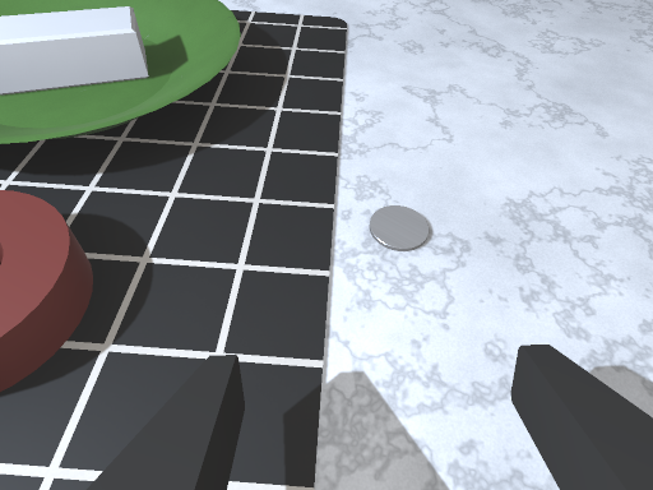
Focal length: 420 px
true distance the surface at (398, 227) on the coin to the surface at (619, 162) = 12.1 centimeters
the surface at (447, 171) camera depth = 19 centimeters
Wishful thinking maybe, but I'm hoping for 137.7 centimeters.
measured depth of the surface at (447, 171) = 19 centimeters
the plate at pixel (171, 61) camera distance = 23.4 centimeters
